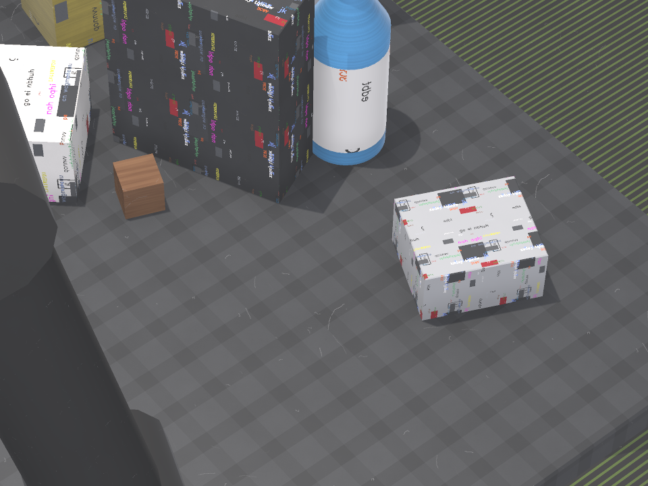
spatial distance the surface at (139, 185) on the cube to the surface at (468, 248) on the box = 0.9ft
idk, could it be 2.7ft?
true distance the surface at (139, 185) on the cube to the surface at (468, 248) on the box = 0.9ft
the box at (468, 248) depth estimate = 5.6ft
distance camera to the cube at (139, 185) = 5.8ft
